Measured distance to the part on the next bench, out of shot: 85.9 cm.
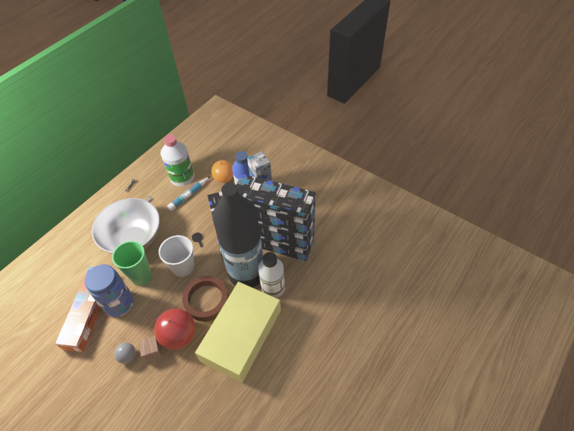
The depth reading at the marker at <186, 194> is 121.6 cm.
